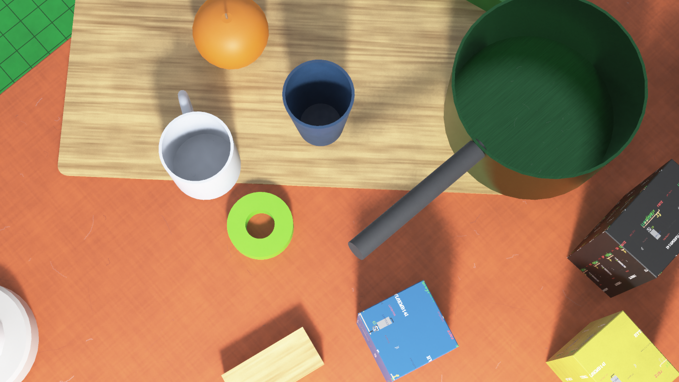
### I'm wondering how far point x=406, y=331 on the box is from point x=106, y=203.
approx. 37.6 cm

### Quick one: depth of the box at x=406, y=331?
approx. 98.7 cm

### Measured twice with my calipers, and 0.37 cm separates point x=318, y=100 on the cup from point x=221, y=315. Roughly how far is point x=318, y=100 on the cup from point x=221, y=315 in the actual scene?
I think there's been a mix-up: it looks like 26.1 cm, not 0.37 cm.

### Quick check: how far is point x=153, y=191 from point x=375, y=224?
approx. 28.8 cm

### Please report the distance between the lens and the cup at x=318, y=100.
approx. 114.5 cm

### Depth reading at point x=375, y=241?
approx. 98.1 cm

